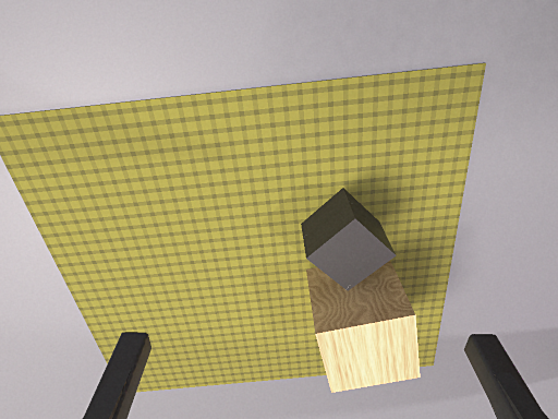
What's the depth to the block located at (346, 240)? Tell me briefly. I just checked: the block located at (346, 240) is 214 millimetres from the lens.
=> The z-distance from the camera to the block located at (346, 240) is 214 millimetres.
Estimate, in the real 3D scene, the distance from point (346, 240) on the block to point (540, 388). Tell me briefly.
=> As the crow flies, point (346, 240) on the block to point (540, 388) is 300 millimetres.
